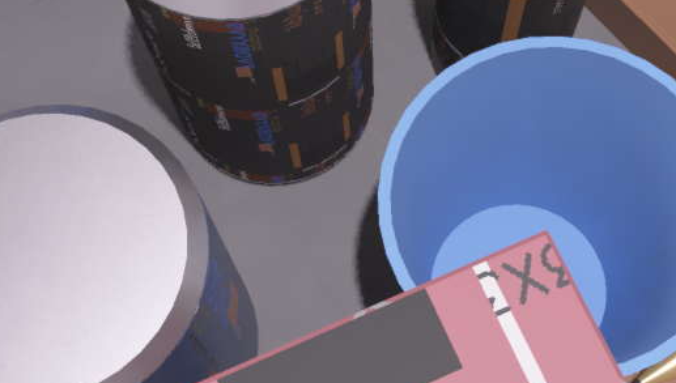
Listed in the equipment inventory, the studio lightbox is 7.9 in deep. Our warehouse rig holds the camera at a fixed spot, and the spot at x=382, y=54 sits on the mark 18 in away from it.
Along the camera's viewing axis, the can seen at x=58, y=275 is 11.5 in out.
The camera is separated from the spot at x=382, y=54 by 18 in.
